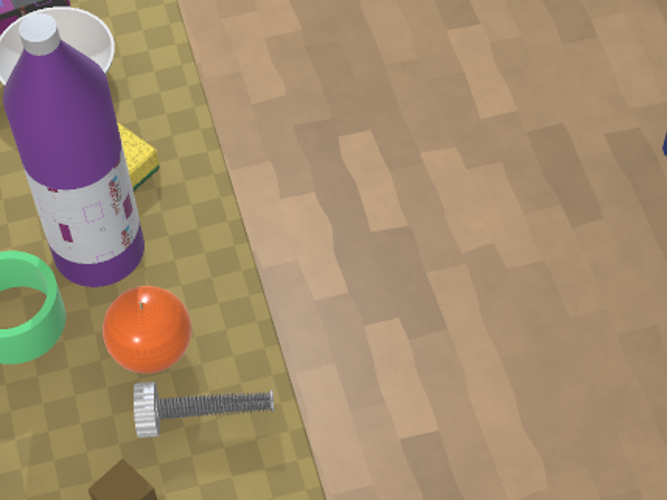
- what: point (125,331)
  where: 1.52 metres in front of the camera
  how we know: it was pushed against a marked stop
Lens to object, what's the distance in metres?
1.52 metres
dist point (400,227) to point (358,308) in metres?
approximately 0.17 metres
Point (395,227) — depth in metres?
approximately 2.58 metres
